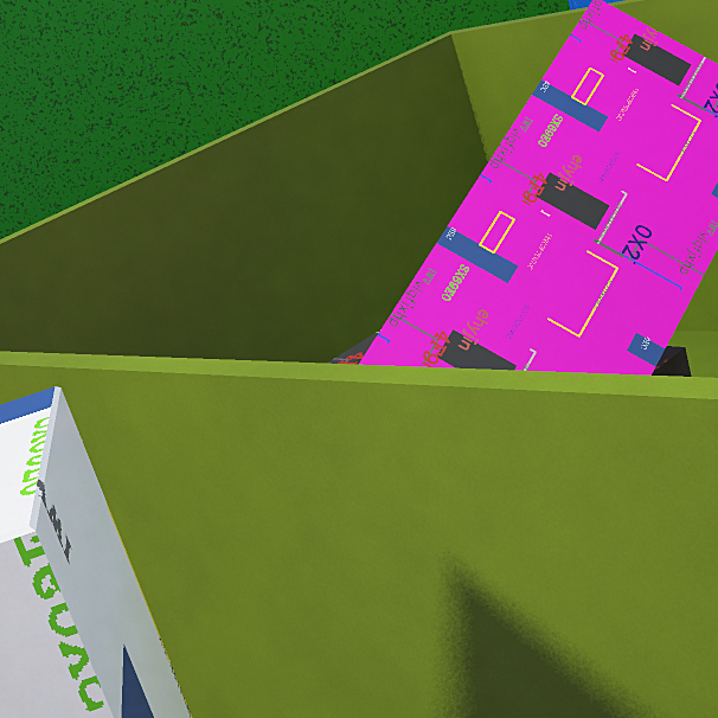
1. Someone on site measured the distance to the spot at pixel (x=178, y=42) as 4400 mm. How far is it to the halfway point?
2200 mm
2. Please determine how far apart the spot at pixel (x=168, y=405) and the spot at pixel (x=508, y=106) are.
500 mm
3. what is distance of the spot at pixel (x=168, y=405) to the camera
443 mm
